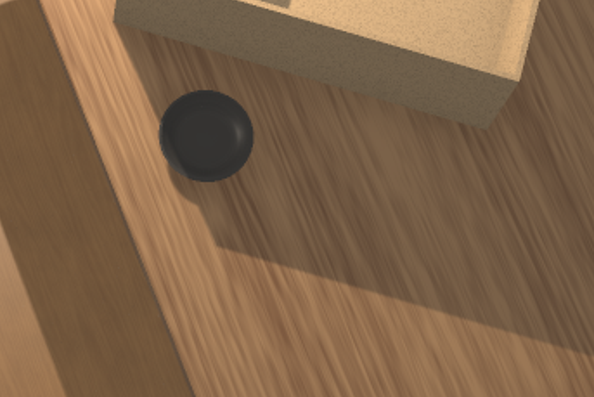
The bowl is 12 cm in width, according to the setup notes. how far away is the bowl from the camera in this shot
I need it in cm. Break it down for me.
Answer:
Actual size ≈ 12.0 cm (your figure)
Edges: (160, 136), (253, 136)
Size in pixels = 253 - 160 = 93 px
Focal length ≈ 2540 px
Depth = focal length × actual size / size in pixels = 2540 × 12.0 / 93 = 327.7 cm
